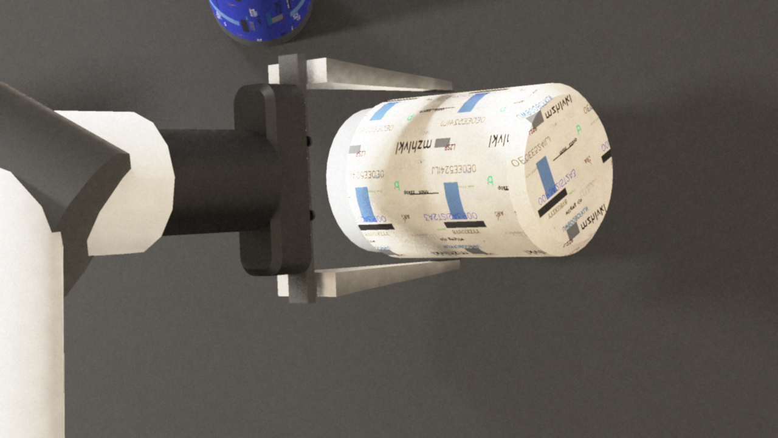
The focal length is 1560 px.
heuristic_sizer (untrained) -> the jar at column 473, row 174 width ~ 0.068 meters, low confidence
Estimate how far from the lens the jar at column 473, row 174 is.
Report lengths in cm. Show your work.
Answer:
Actual span ≈ 8.4 cm
Edge pixels: (468, 92), (470, 257)
Span in pixels = sqrt((470 - 468)^2 + (257 - 92)^2) = 165 px
Distance from the camera = focal length * actual span / span in pixels = 1560 * 8.4 / 165 = 79.4 cm
